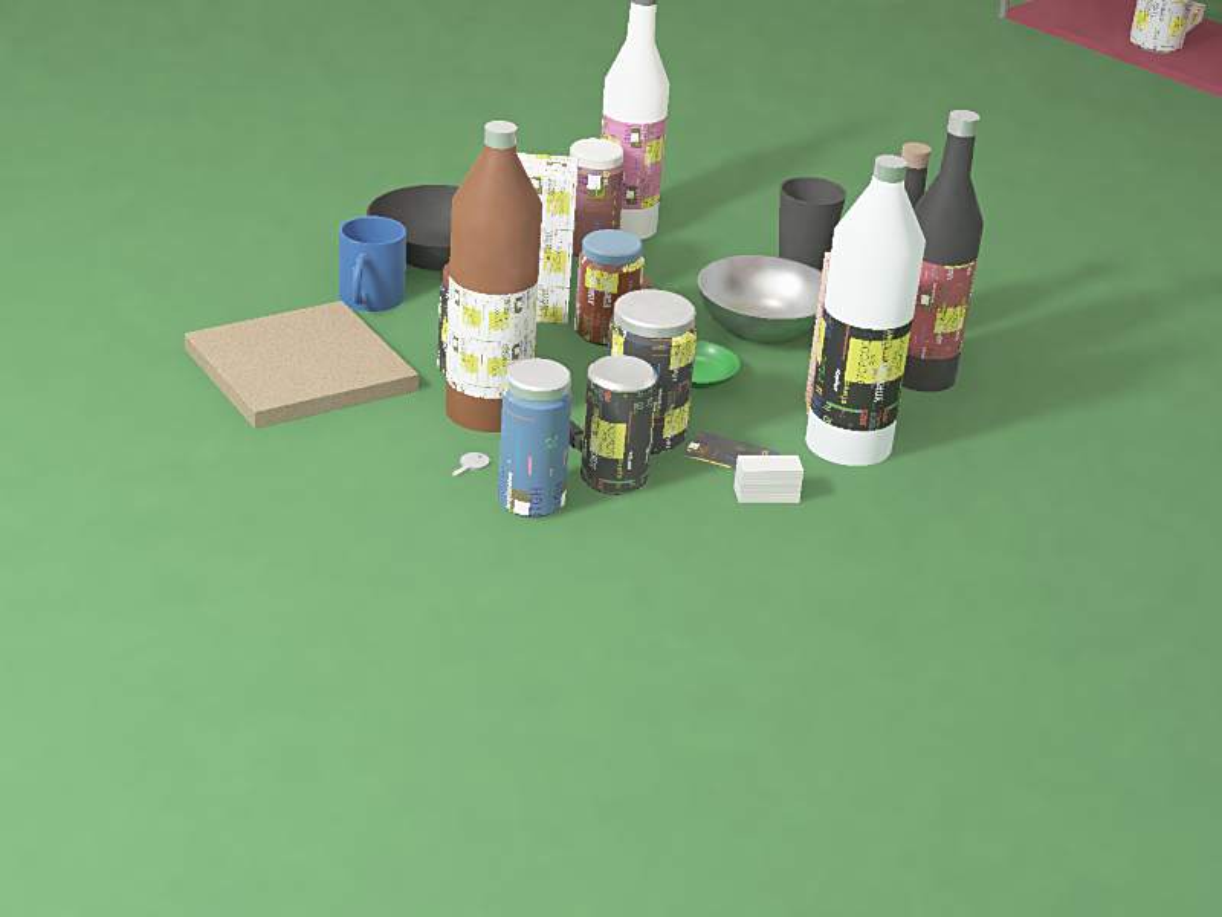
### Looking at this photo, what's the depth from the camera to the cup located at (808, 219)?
approx. 236 centimetres

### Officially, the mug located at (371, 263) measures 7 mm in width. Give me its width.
7 mm can't be right. It looks like about 7 centimetres.

